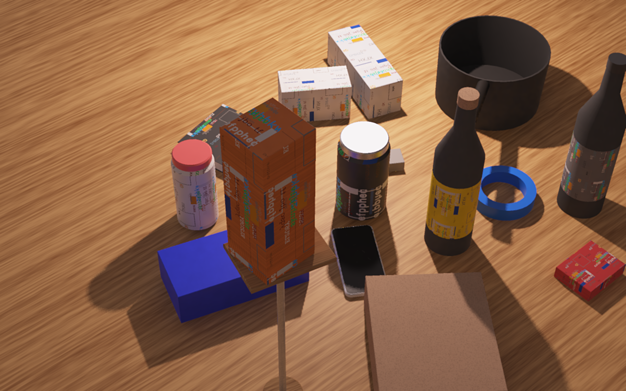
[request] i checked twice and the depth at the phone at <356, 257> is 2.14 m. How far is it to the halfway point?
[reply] 1.07 m.
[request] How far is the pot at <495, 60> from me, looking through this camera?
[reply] Approx. 2.61 m.
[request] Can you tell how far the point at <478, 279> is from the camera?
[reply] Approx. 2.01 m.
